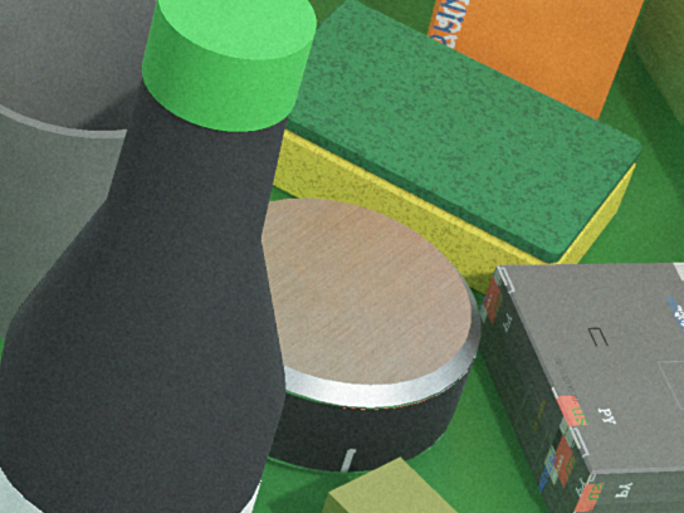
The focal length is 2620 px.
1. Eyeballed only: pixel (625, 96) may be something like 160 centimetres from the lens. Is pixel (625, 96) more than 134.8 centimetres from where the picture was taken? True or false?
false
